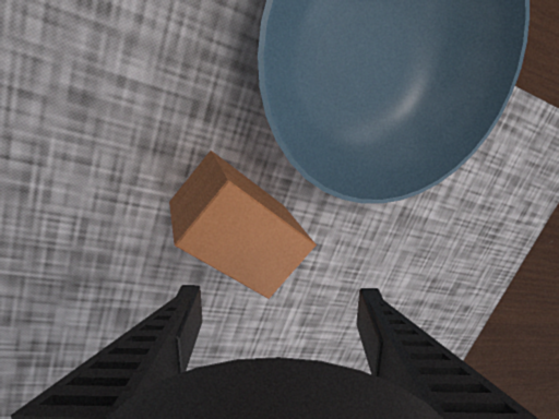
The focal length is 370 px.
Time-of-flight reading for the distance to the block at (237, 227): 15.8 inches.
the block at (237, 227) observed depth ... 15.8 inches.
